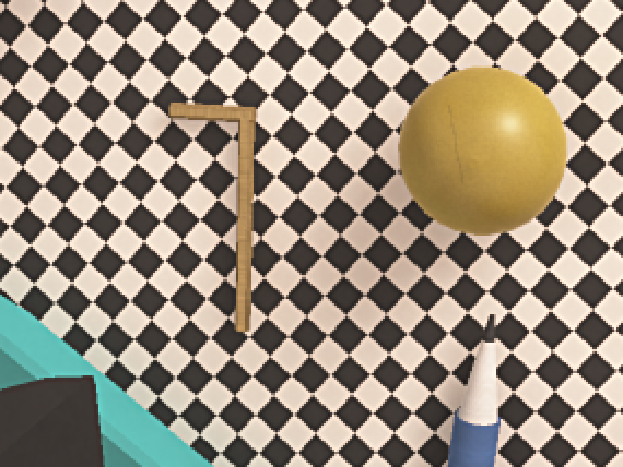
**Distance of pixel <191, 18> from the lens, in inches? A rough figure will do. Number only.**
13

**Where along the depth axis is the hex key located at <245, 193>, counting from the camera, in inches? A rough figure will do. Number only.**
13

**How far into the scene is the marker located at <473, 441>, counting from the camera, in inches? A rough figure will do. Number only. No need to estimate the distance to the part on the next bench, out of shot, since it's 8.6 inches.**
13

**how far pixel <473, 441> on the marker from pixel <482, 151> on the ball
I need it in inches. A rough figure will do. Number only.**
3

